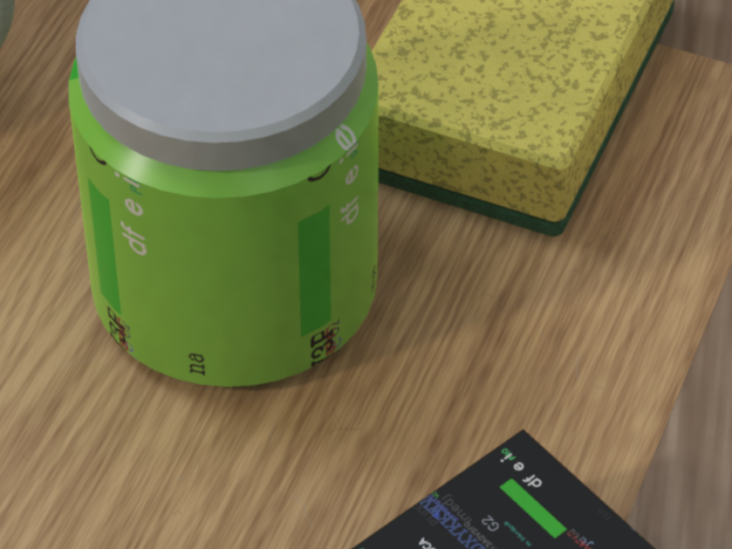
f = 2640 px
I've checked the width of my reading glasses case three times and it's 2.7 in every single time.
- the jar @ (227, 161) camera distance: 27.9 in
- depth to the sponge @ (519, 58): 32.5 in
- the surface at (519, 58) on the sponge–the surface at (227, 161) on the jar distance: 5.9 in
